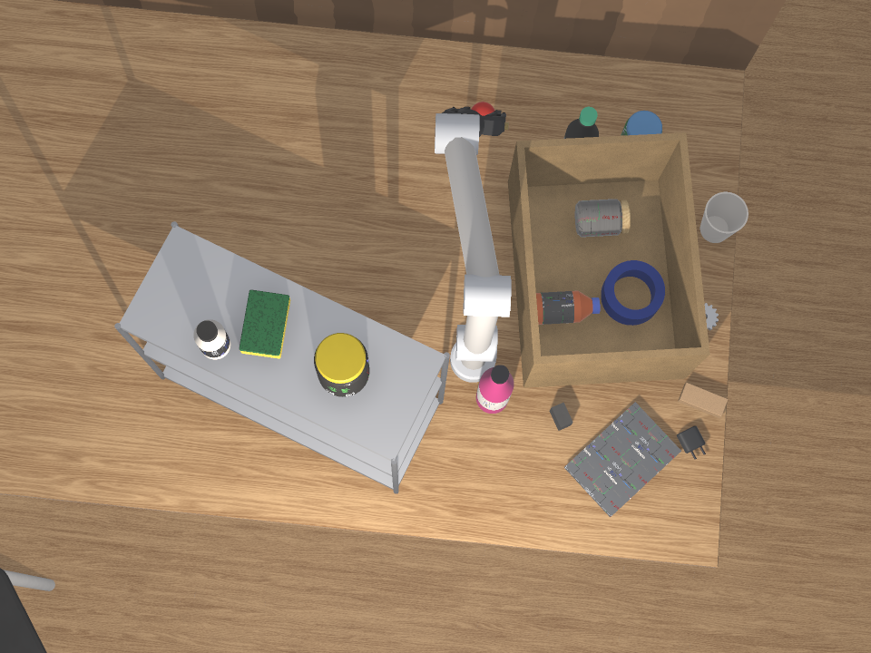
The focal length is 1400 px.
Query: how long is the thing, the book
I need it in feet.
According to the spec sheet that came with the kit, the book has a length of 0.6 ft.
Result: 0.6 ft
